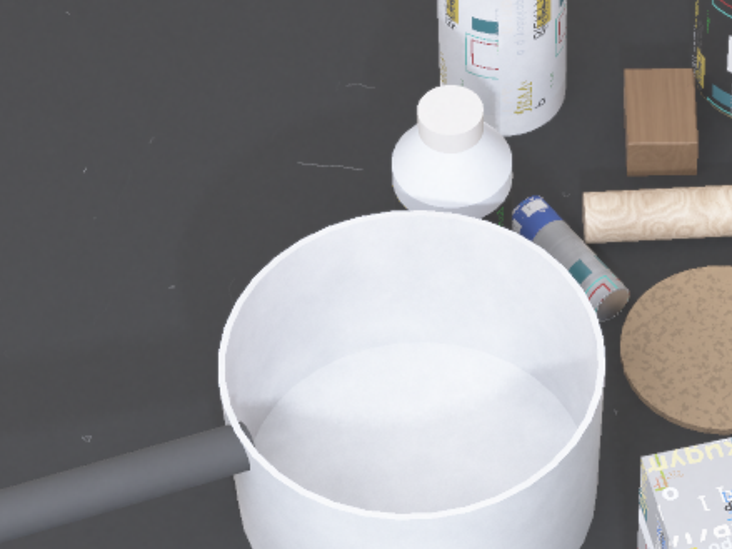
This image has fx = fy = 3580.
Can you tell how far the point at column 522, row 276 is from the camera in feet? 5.3 ft.
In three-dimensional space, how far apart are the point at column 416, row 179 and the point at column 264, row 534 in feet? 0.6 ft.
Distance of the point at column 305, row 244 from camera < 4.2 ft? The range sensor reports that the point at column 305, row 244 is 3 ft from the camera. Yep.
